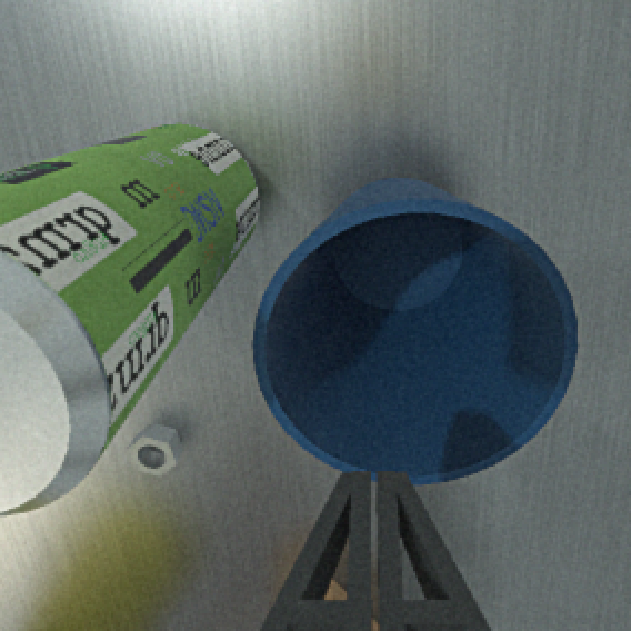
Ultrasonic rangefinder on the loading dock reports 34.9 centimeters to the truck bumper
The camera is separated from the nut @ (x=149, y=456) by 25.7 centimeters.
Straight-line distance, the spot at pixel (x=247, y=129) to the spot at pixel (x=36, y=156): 7.9 centimeters.
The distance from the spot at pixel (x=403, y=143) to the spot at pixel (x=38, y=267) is 14.1 centimeters.
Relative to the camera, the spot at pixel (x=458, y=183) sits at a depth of 19.4 centimeters.
